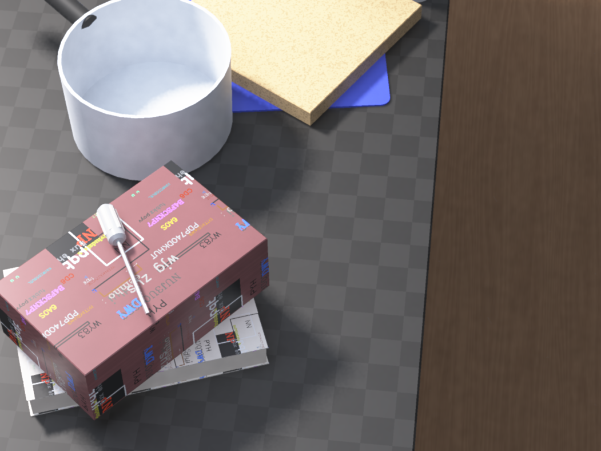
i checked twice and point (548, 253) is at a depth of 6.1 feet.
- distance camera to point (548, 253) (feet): 6.1
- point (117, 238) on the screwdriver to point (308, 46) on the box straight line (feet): 0.9
